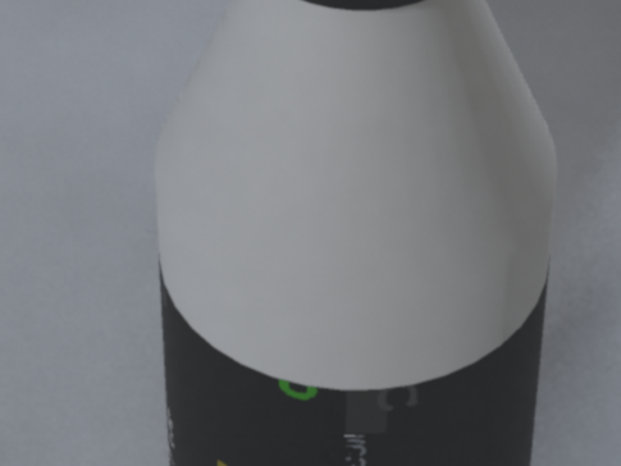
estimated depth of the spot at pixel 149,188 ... 52 cm
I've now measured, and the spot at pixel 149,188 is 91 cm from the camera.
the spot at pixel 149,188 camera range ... 91 cm
